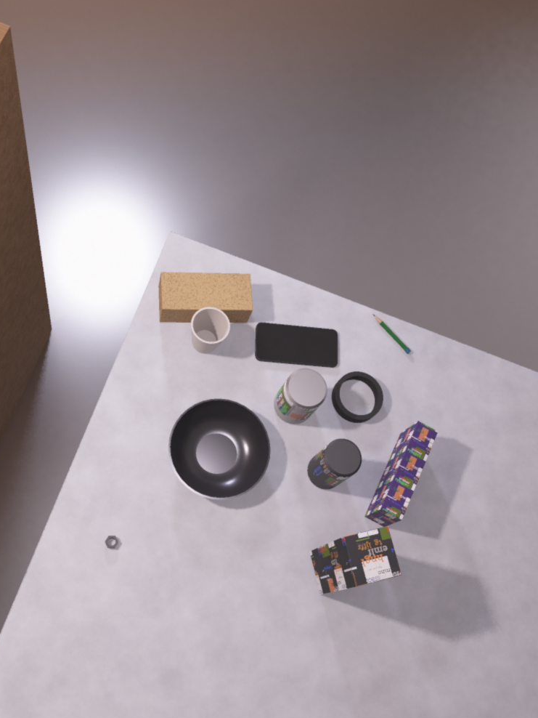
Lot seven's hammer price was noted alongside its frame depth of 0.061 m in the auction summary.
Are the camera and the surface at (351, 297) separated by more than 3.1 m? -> nope
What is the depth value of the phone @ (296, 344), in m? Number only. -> 1.5
